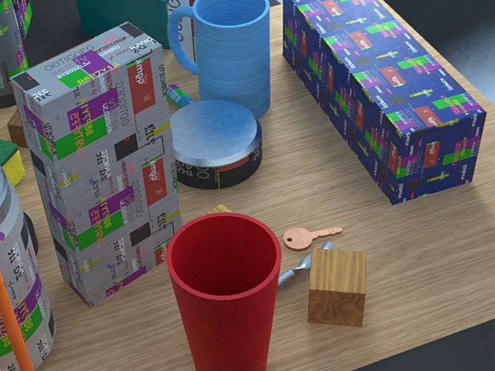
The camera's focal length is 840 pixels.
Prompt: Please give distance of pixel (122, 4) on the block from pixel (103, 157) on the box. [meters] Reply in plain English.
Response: About 0.333m apart.

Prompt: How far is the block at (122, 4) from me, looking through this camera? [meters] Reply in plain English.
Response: About 0.836m from the camera.

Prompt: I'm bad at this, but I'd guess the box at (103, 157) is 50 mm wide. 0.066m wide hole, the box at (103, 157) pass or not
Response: no

